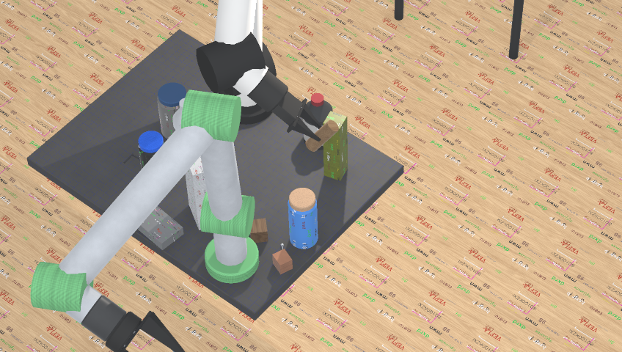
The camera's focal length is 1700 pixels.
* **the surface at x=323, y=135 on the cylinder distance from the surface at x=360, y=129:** 134 centimetres
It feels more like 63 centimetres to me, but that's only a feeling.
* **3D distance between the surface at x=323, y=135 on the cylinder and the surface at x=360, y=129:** 134 centimetres
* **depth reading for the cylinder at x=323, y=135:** 364 centimetres
